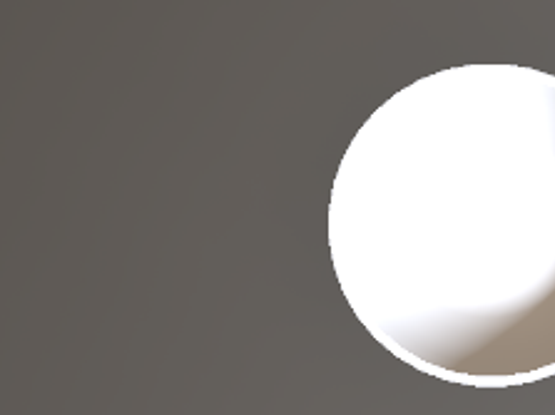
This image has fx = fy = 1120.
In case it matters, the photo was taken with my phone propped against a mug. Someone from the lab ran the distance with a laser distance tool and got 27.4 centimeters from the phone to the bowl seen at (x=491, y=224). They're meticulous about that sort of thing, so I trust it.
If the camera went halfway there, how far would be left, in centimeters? 13.7 centimeters
